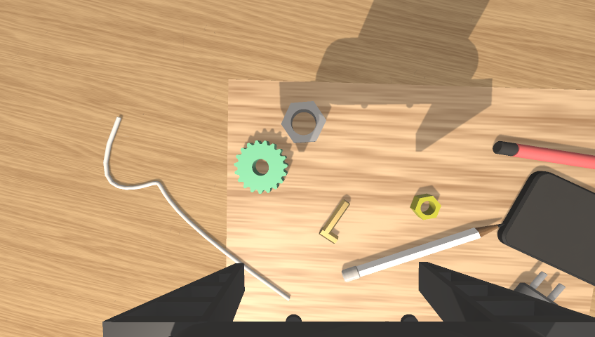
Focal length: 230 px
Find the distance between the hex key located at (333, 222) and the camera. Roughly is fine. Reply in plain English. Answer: Looks like 0.2m.
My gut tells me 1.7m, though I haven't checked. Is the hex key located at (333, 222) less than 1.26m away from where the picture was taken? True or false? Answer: True.
